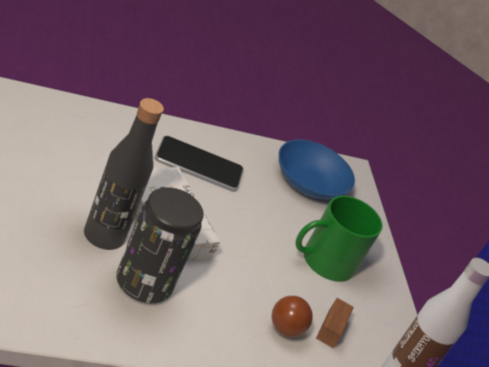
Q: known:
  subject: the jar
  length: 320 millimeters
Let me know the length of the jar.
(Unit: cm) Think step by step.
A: Actual span: about 32.0 cm (from the question)
Answer: 32.0 cm
